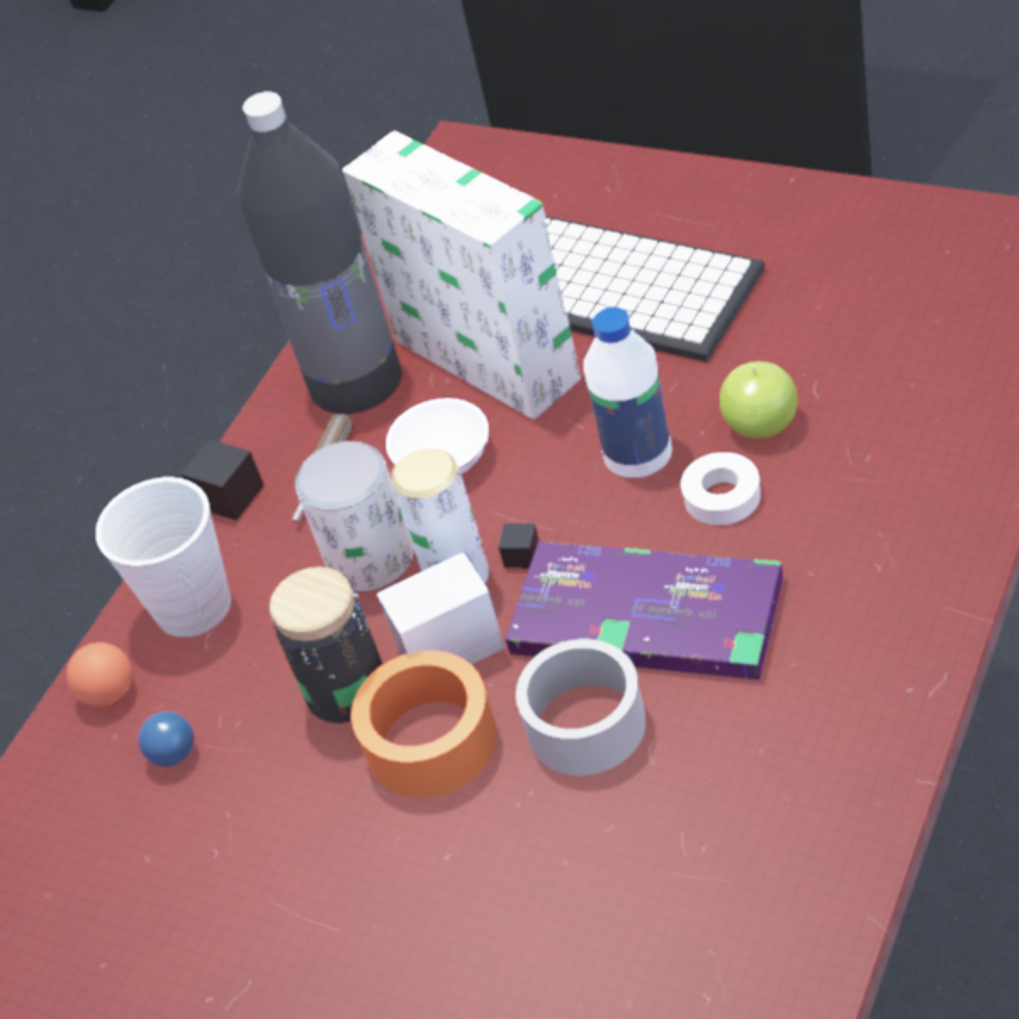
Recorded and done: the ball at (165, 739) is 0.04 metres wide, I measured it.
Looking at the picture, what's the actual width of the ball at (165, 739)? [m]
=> 0.04
